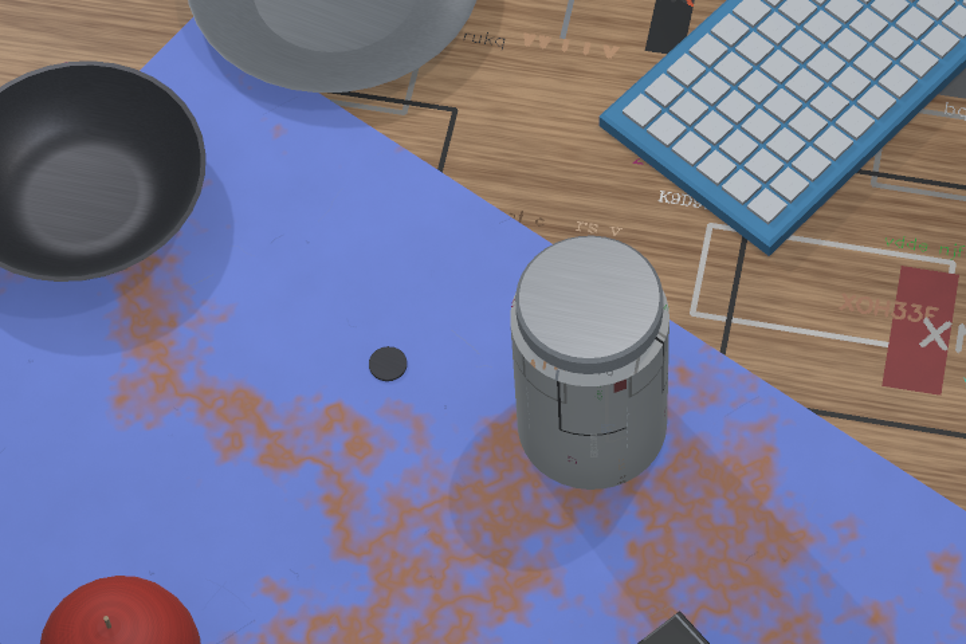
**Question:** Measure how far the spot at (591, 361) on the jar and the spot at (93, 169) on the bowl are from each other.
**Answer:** 38 centimetres

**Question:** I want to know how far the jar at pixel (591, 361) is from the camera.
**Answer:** 151 centimetres

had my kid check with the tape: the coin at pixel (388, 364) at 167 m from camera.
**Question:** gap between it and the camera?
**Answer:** That 167 m doesn't fit this picture. I'd estimate 167 centimetres.

